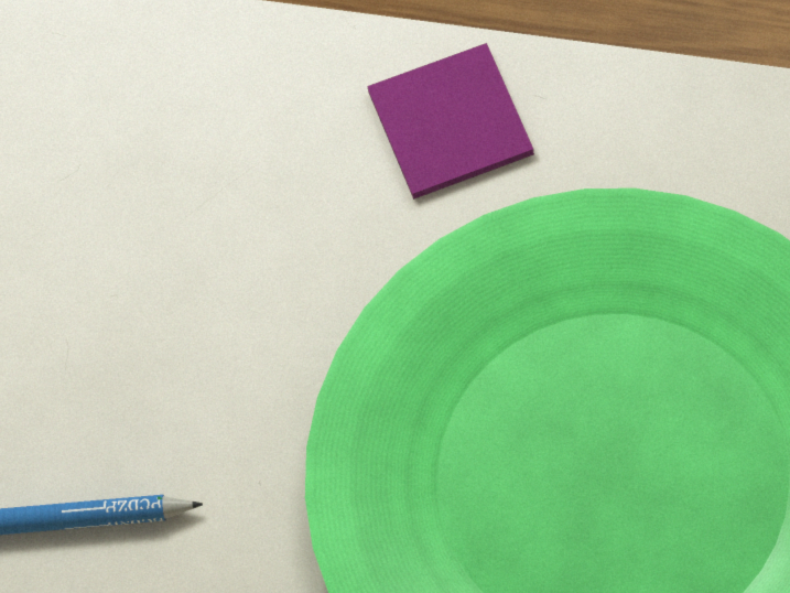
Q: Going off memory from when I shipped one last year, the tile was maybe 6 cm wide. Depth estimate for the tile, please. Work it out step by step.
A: Real size ≈ 5.8 cm
Endpoints: (390, 142), (510, 98)
Size in pixels = sqrt((510 - 390)^2 + (142 - 98)^2) = 128 px
Focal length ≈ 2760 px
Depth = focal length * real size / size in pixels = 2760 * 5.8 / 128 = 125.1 cm
